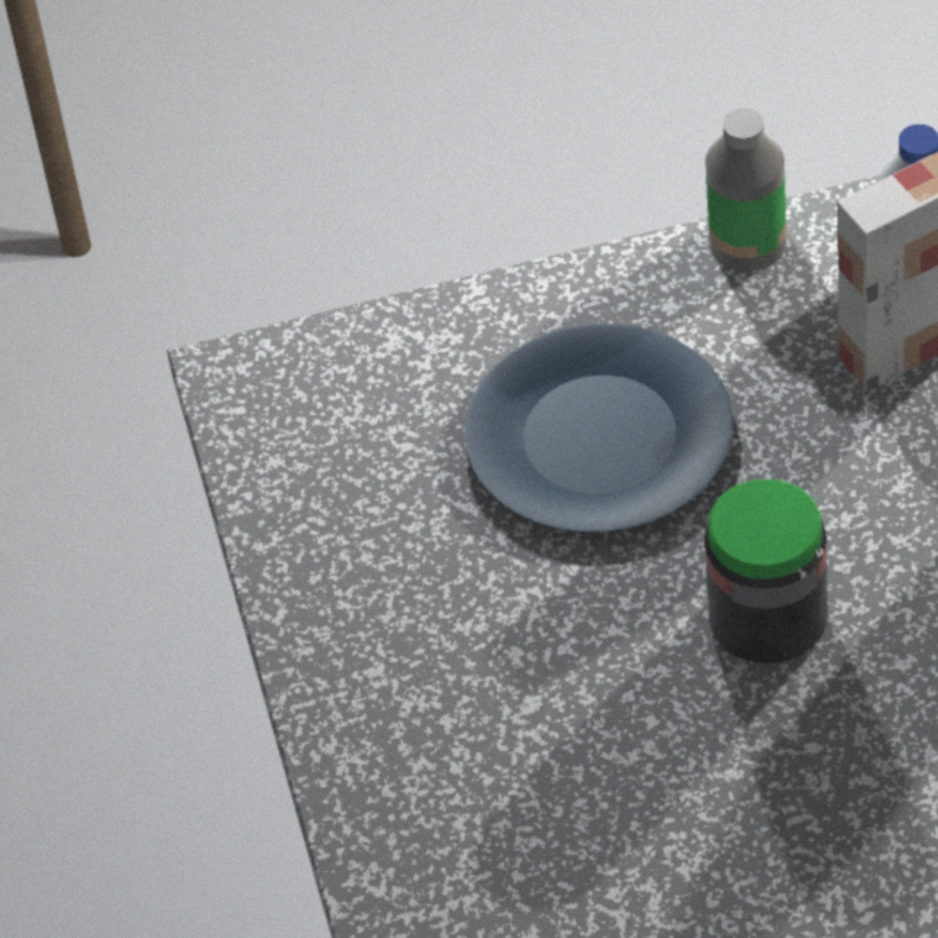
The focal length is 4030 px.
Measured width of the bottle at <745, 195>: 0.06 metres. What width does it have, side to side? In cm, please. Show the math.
Actual size = 6.0 cm (from the question)
No estimate is needed, so the answer is 6.0 cm.
